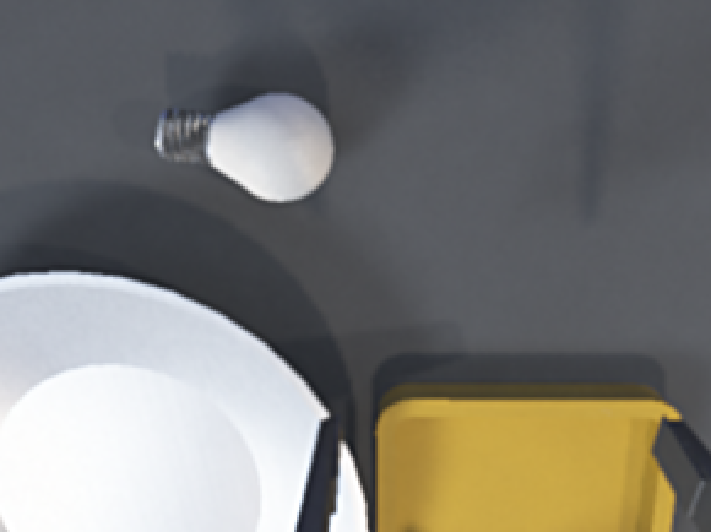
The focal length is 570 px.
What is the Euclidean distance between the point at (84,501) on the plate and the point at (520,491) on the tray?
Approx. 5.8 inches
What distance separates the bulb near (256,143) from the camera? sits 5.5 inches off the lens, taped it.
5.5 inches
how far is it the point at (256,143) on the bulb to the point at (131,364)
Approx. 3.4 inches
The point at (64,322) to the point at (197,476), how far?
Approx. 2.6 inches
